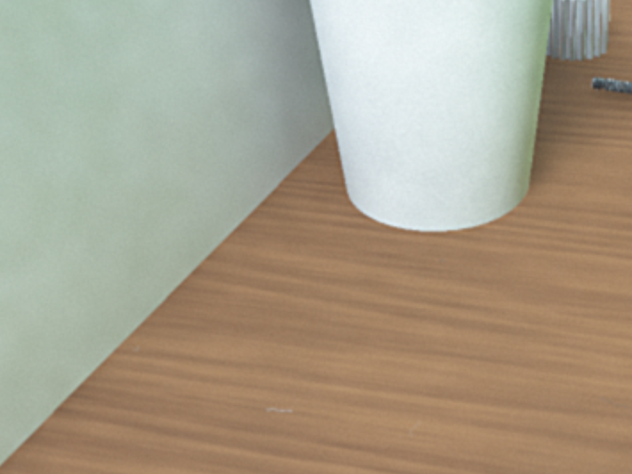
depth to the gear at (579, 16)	42.8 cm
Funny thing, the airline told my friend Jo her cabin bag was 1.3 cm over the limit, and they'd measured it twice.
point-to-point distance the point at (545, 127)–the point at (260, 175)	9.3 cm
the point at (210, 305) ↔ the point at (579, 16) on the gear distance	17.5 cm
